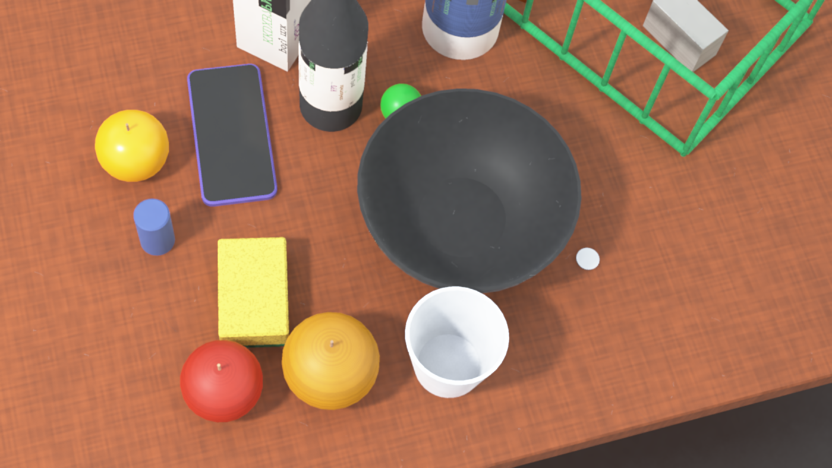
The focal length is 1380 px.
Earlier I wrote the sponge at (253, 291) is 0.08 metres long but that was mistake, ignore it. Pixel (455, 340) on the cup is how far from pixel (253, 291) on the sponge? about 0.183 metres
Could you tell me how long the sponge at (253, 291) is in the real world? about 0.096 metres
